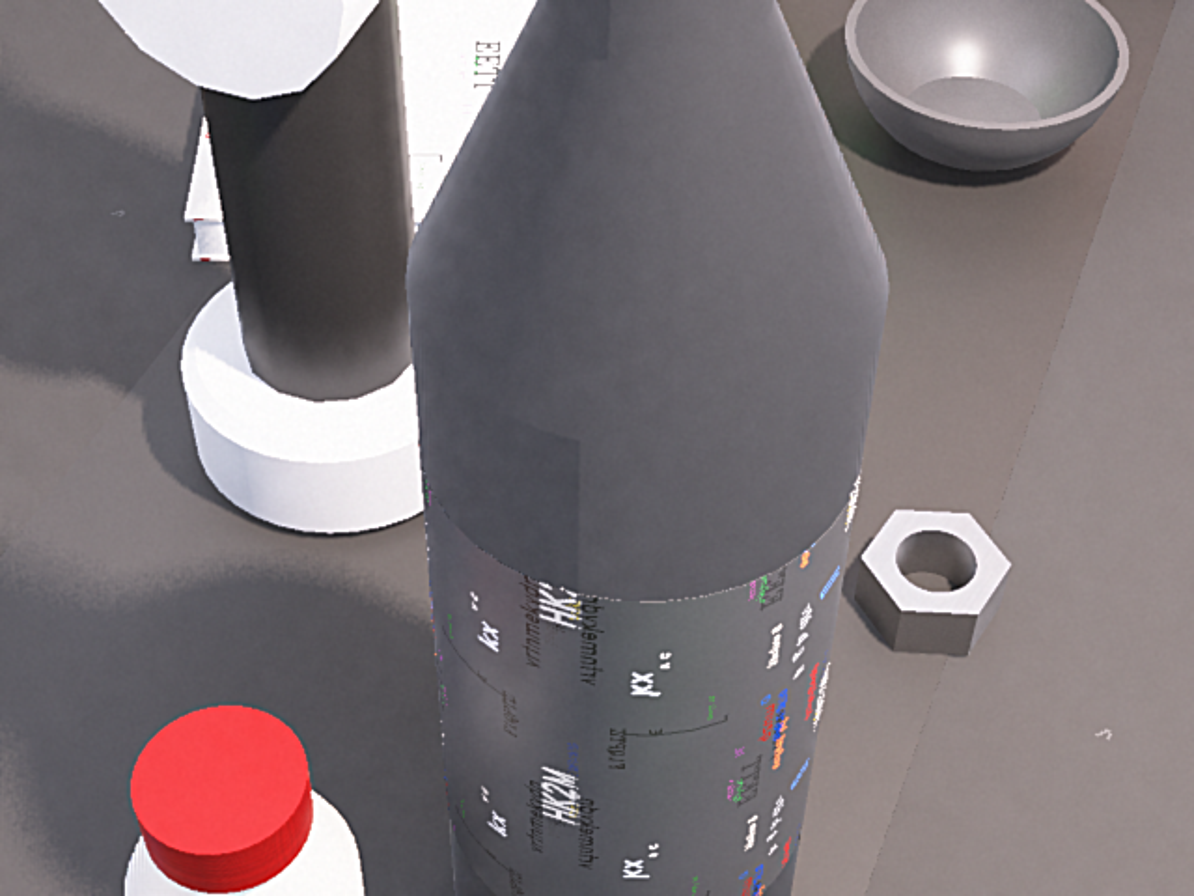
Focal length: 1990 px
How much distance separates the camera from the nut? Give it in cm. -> 51 cm
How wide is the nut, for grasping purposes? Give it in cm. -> 4 cm
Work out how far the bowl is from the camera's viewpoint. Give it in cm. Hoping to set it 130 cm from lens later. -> 65 cm
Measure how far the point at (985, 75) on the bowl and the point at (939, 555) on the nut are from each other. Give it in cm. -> 21 cm
